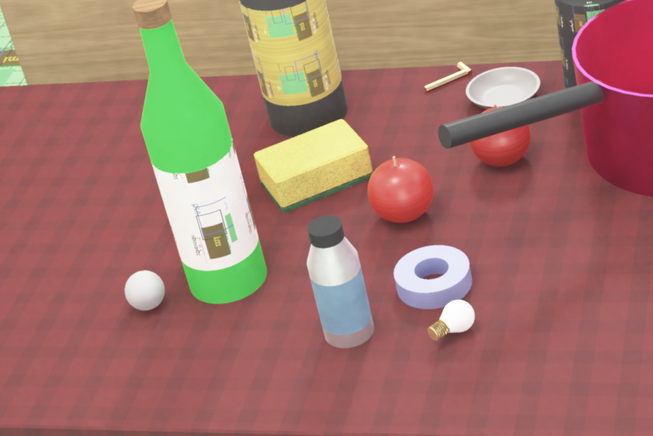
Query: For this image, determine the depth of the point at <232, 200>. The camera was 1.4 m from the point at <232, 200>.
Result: 1.4 m
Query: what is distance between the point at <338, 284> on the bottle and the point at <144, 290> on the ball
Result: 0.21 m
